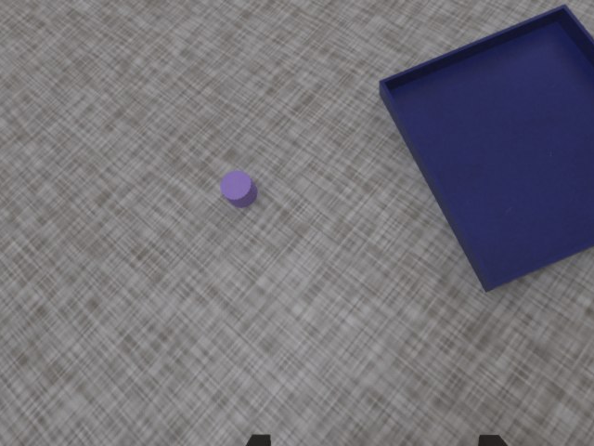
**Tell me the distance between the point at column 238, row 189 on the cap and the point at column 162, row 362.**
10 centimetres

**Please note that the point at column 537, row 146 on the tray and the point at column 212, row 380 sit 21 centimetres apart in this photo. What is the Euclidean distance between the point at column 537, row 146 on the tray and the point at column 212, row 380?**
21 centimetres

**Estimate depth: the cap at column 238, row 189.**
23 centimetres

